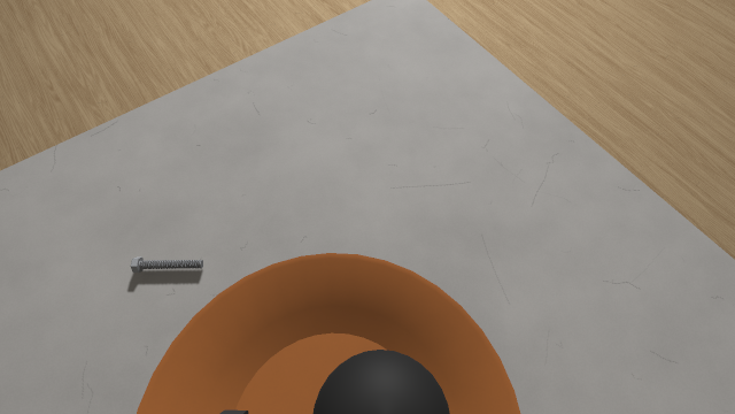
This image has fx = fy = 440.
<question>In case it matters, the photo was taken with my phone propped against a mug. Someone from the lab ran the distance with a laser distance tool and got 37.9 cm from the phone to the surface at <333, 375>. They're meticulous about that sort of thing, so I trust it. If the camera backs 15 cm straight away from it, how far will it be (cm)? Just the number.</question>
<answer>52.9</answer>
